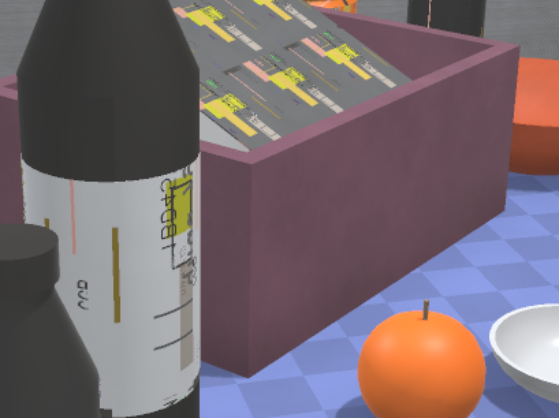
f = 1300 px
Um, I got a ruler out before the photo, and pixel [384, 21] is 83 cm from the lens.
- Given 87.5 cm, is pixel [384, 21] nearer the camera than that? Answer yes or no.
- yes
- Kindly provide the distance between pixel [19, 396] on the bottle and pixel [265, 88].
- 34.1 cm
